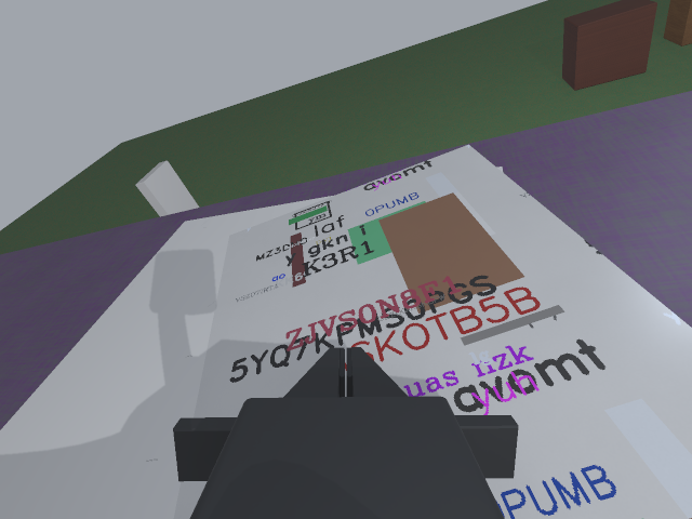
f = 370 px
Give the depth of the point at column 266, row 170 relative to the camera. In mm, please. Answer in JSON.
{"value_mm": 2626}
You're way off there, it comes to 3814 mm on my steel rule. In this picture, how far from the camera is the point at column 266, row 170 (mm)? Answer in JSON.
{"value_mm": 3814}
